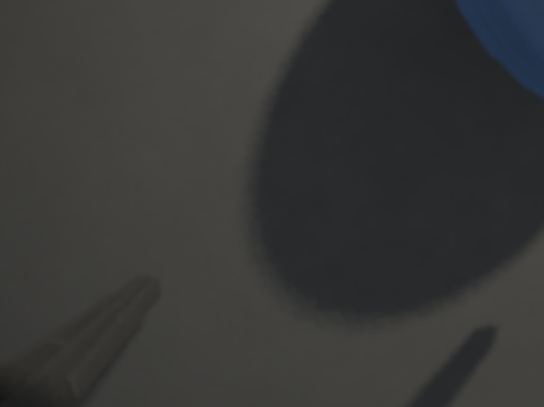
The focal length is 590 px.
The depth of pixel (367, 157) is 108 mm.
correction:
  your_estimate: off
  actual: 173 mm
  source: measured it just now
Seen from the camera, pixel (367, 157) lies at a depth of 173 mm.
